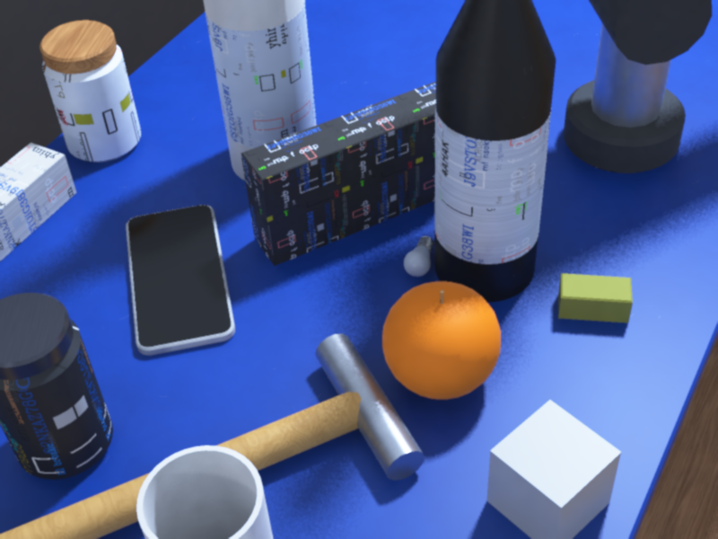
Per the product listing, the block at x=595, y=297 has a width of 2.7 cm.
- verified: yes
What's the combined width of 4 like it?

10.8 cm

